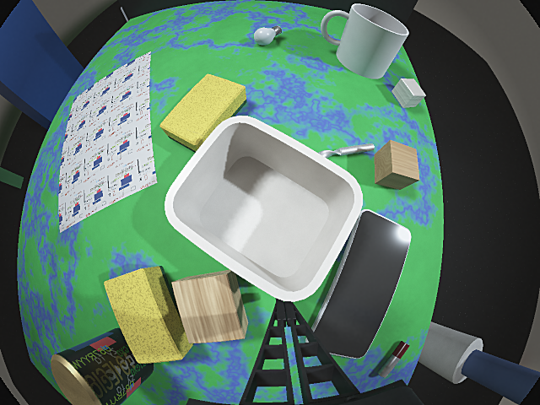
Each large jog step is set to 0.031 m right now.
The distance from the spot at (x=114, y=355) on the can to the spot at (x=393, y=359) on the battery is 0.302 m.
